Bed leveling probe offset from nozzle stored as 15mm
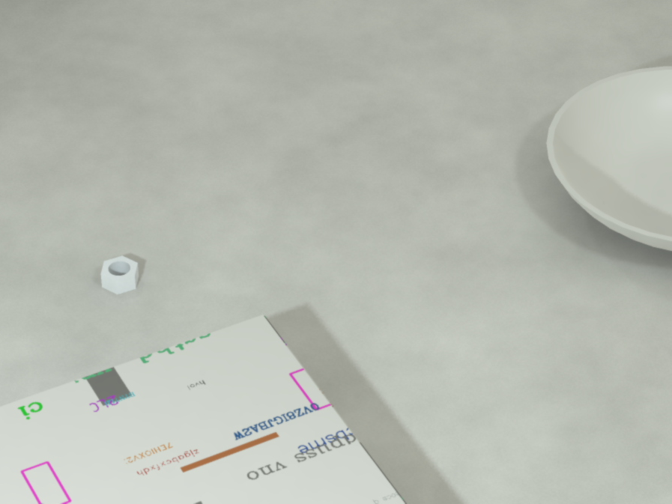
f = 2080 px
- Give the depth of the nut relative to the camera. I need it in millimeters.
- 980 mm.
